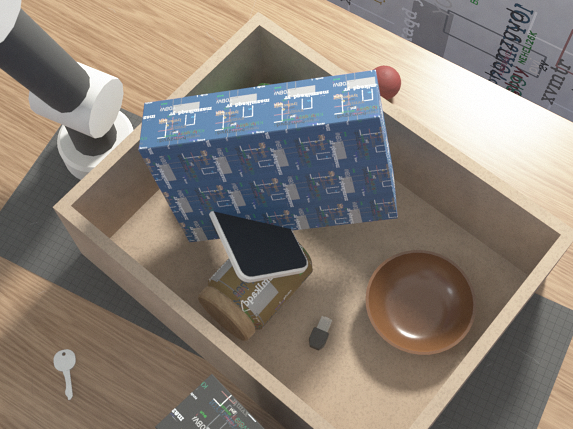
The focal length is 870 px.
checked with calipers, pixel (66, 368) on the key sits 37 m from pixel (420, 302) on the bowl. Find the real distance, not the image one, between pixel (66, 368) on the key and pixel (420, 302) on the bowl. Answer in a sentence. Roughly 37.2cm. The 37 m figure must have the wrong number or unit.
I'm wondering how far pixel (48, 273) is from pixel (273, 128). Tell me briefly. I'd say 34.2cm.
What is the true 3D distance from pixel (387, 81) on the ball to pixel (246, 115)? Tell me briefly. 28.2cm
